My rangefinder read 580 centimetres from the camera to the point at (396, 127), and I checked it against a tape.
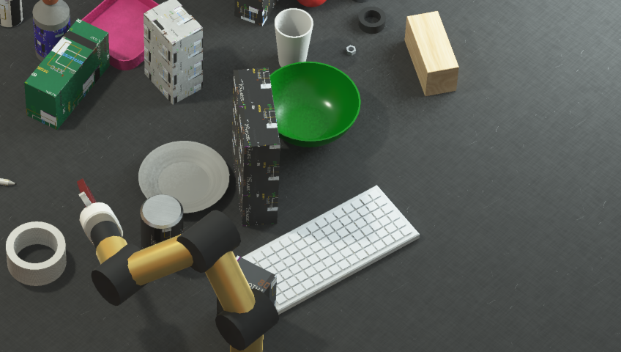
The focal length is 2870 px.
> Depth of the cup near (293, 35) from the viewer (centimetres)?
588
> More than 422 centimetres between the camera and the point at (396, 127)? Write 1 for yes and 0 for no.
1
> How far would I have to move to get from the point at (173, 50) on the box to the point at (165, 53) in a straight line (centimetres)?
4
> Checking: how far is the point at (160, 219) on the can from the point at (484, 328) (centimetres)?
65
